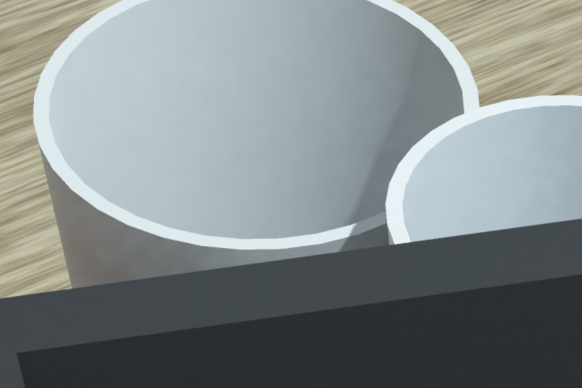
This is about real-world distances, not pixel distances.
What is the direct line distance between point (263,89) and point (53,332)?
22.1 centimeters
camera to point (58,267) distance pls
203.3 centimeters
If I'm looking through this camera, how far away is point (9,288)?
202.1 centimeters
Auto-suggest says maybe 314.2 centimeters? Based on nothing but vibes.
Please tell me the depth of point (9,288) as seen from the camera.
202.1 centimeters
